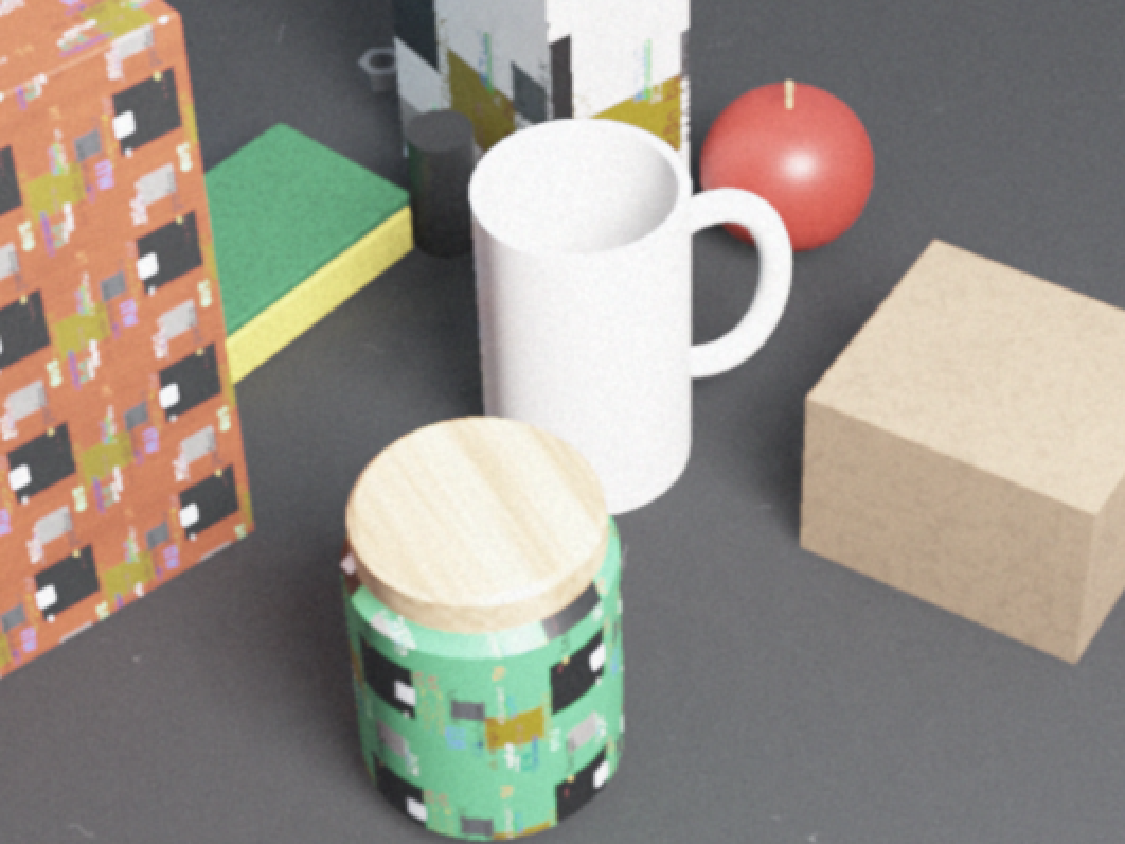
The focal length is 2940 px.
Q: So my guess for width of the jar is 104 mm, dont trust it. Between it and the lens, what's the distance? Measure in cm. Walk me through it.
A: True span ≈ 7.7 cm
Opposite edges: (349, 636), (620, 621)
Span in the image = √((620 − 349)² + (636 − 621)²) = 271 px
Depth = focal length × true span / span in the image = 2940 × 7.7 / 271 = 83.5 cm
